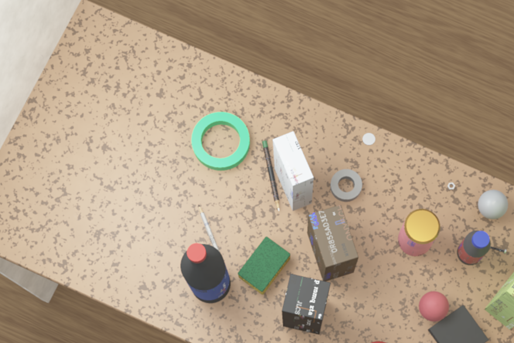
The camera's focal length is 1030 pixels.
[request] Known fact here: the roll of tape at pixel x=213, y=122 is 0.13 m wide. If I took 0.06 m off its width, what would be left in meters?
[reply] 0.07 m.
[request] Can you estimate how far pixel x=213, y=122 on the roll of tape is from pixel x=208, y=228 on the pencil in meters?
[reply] 0.24 m.
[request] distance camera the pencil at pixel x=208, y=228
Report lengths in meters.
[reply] 2.3 m.
